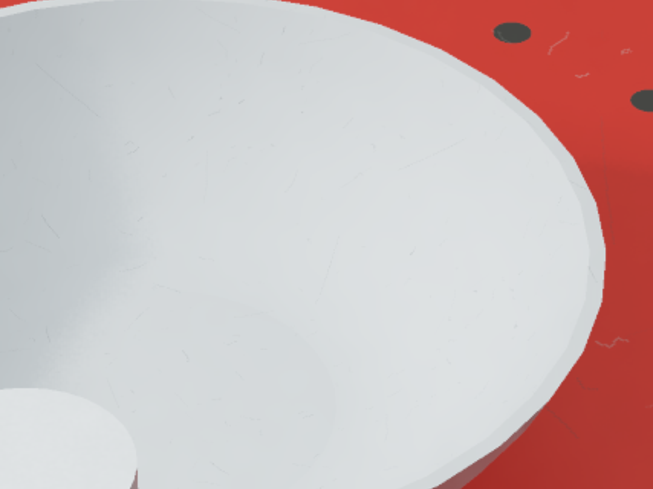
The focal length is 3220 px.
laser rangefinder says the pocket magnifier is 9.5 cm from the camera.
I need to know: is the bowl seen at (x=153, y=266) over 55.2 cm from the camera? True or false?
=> True
